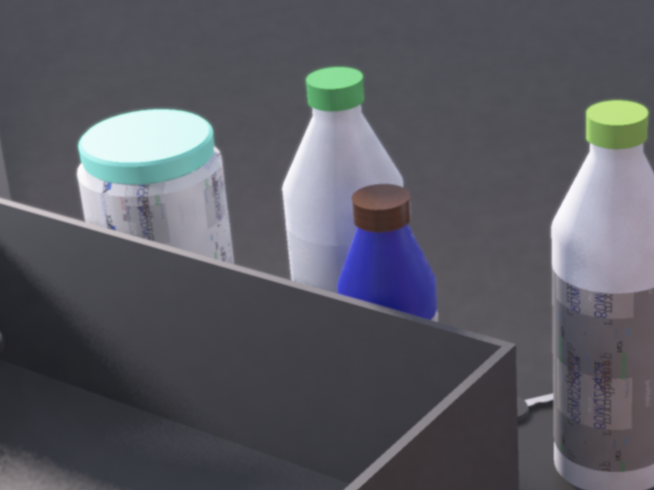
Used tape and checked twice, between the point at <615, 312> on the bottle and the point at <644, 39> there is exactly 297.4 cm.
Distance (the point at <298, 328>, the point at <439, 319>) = 180.7 cm
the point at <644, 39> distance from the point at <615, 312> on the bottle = 297.4 cm
